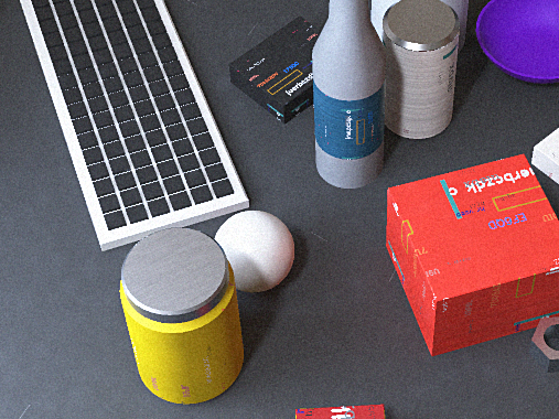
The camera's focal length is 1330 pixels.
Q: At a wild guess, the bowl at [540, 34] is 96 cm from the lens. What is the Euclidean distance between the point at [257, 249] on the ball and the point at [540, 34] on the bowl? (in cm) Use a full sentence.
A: Taking depth into account, the point at [257, 249] on the ball and the point at [540, 34] on the bowl are 40 cm apart.
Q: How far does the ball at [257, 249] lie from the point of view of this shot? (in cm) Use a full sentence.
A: The z-distance from the camera to the ball at [257, 249] is 105 cm.
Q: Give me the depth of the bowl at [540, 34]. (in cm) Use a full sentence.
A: Relative to the camera, the bowl at [540, 34] sits at a depth of 126 cm.
